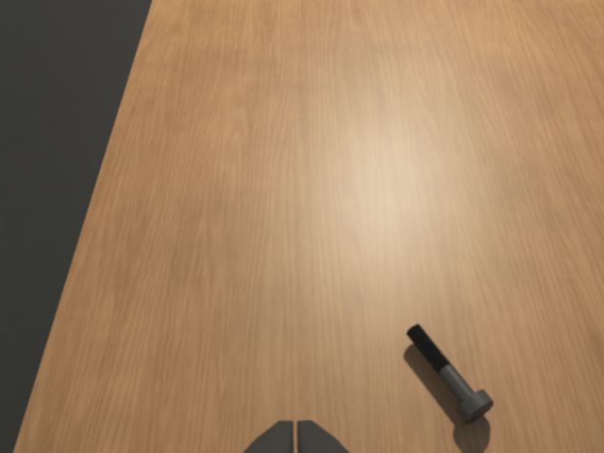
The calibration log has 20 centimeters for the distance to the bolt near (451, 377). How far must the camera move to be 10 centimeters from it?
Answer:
10 centimeters
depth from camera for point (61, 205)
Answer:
27.4 centimeters
